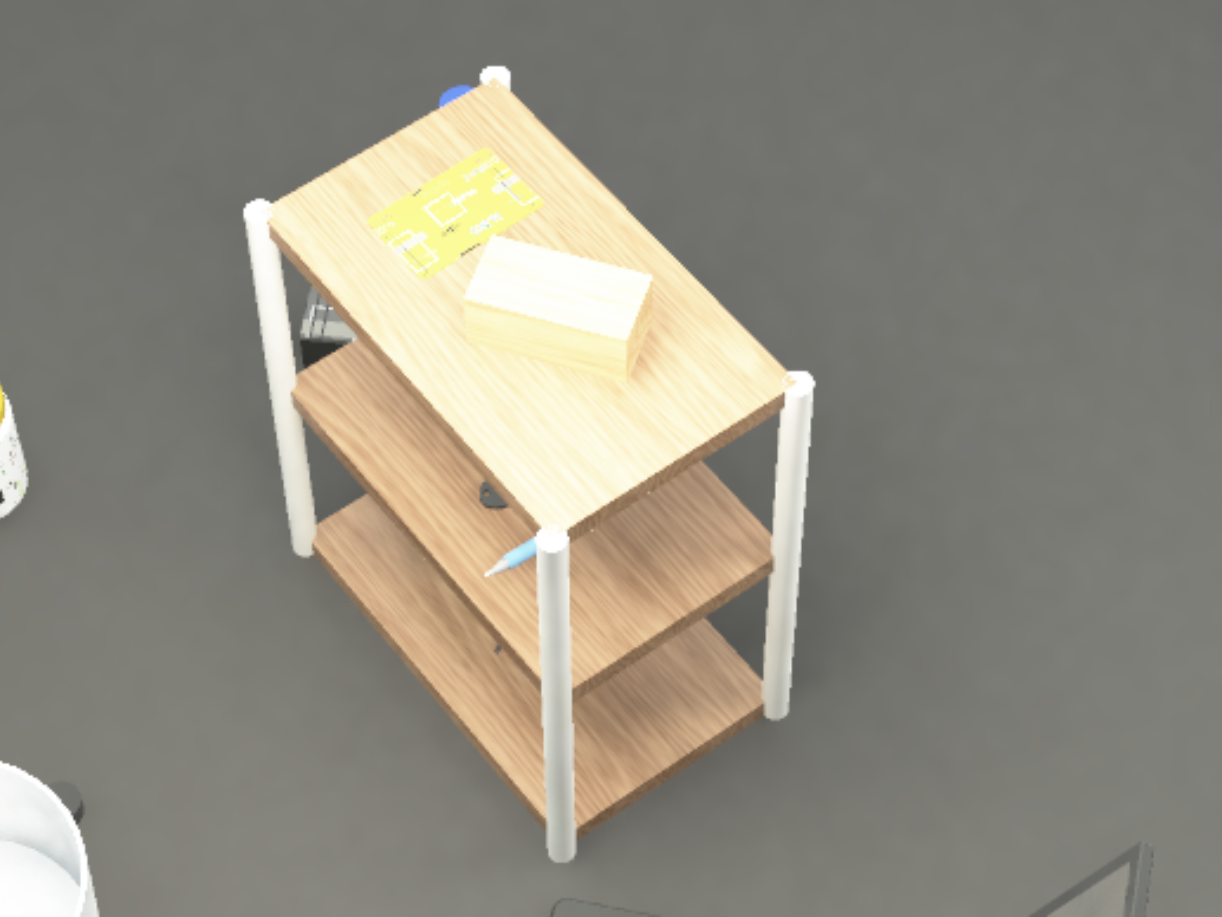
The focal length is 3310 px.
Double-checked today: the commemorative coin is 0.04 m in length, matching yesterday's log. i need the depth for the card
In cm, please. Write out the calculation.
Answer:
True size ≈ 8.2 cm
Opposite edges: (395, 250), (513, 176)
Apparent size = √((513 - 395)² + (250 - 176)²) = 139 px
Depth = focal length × true size / apparent size = 3310 × 8.2 / 139 = 195.3 cm
